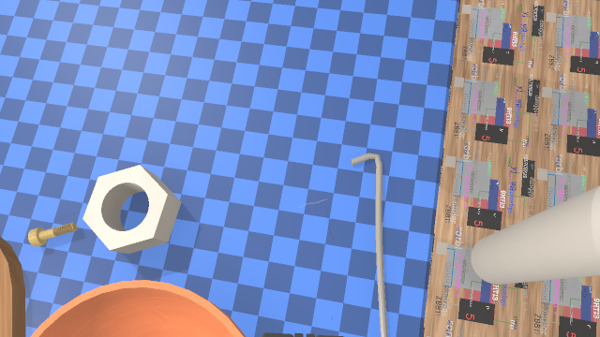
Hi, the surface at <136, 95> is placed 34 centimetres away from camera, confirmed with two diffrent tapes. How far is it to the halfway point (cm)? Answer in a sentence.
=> That comes to 17 centimetres.
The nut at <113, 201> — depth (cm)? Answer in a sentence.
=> The nut at <113, 201> has a depth from the camera of 30.7 centimetres.
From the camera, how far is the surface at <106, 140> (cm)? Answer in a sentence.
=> The range from the camera to the surface at <106, 140> is 33.3 centimetres.
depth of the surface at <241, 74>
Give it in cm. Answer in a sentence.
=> The depth of the surface at <241, 74> is 33.6 centimetres.
